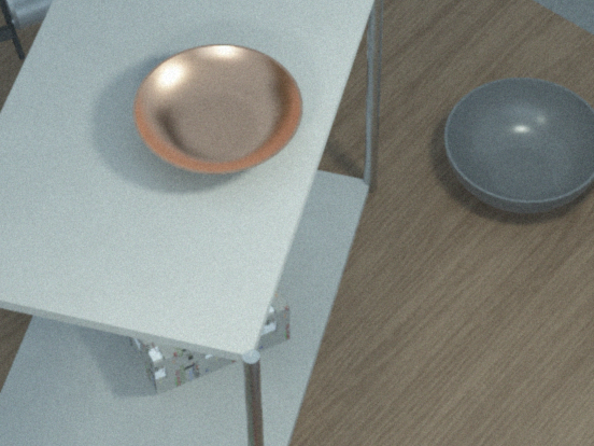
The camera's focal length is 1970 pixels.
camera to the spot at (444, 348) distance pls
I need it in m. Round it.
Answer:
About 2.1 m
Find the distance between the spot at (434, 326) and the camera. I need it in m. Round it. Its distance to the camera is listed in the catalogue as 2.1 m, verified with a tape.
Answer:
2.1 m
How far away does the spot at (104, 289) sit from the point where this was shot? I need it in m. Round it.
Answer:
About 1.7 m
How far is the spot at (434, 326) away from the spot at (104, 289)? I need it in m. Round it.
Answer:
About 0.5 m
